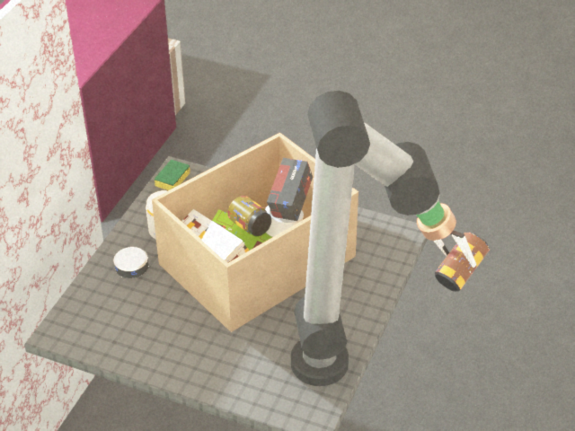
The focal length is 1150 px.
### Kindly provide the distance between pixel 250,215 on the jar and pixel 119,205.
1.78 m.

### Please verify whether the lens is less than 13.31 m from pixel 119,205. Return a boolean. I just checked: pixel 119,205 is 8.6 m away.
True

